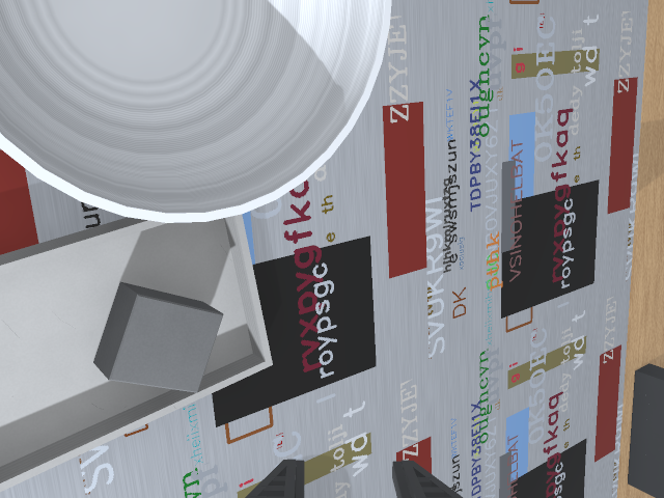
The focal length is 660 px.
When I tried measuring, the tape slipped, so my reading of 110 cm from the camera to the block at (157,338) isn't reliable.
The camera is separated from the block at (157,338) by 23 cm.
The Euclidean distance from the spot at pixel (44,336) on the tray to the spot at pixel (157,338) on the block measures 4 cm.
